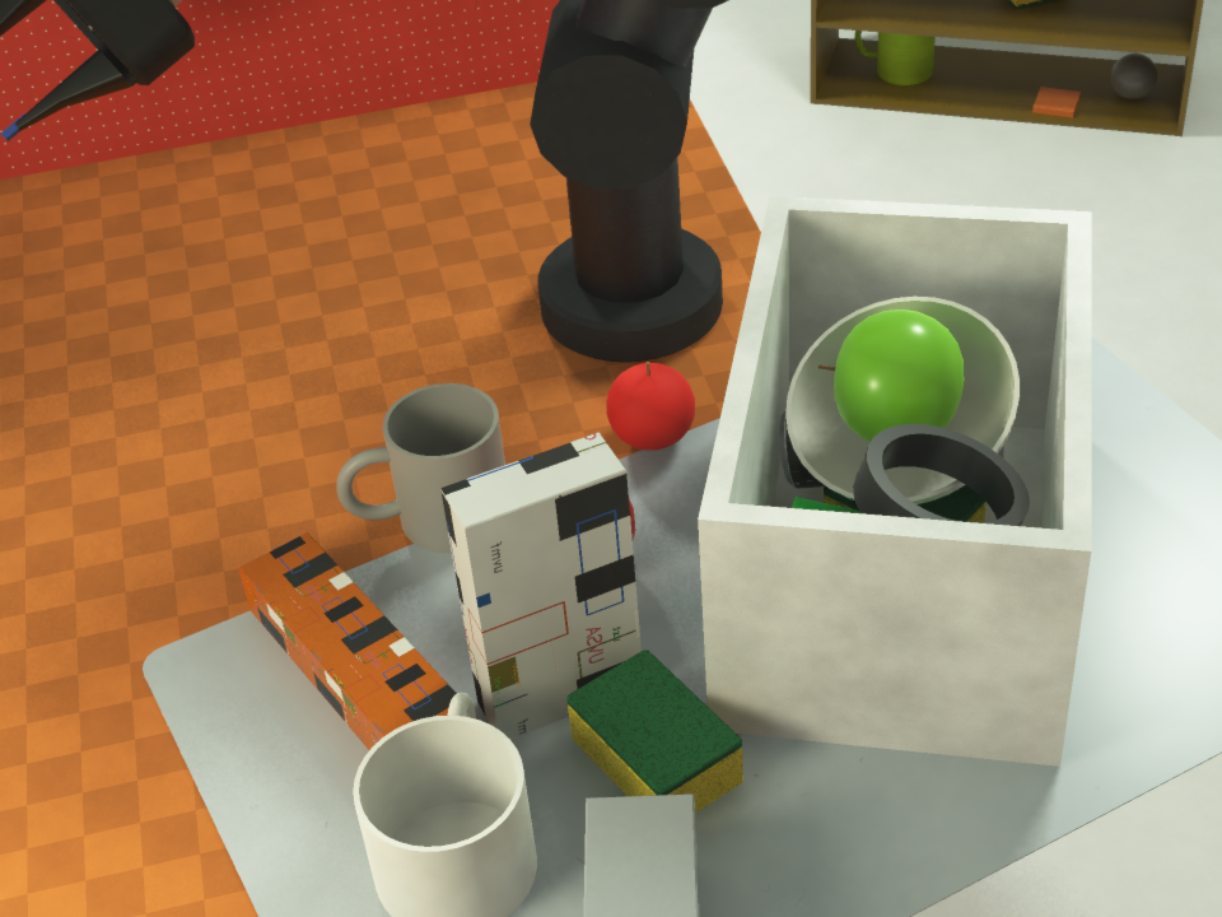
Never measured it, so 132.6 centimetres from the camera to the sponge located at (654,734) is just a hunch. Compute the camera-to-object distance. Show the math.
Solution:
Actual span ≈ 9.7 cm
Edges: (596, 679), (716, 799)
Span in pixels = √((716 - 596)² + (799 - 679)²) = 170 px
Focal length ≈ 1880 px
Distance from the camera = focal length × actual span / span in pixels = 1880 × 9.7 / 170 = 107.3 cm
